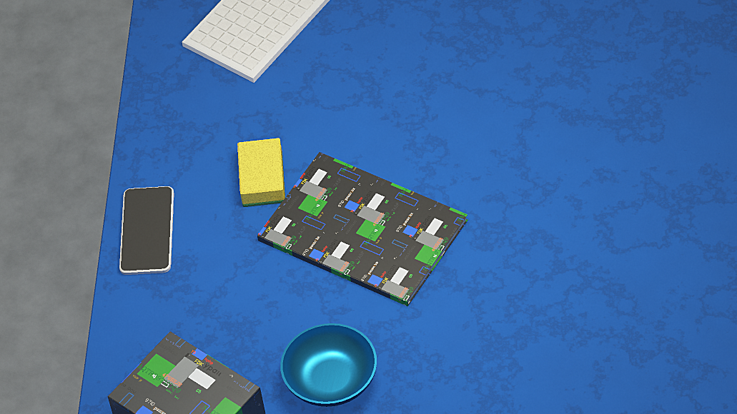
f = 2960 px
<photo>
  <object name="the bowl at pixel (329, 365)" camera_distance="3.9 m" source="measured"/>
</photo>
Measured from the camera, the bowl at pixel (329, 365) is 3.9 m away.
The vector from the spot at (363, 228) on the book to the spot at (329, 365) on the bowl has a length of 0.2 m.
